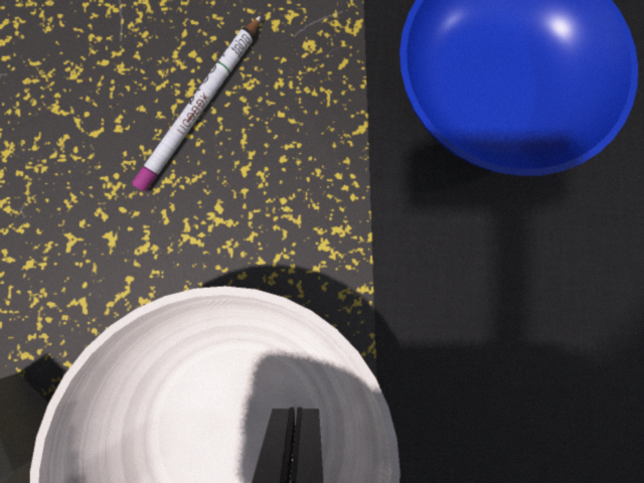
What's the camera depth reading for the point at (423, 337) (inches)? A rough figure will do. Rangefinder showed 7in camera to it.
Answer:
It's 7in away.
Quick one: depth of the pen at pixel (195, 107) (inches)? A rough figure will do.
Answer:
The depth is 7in.
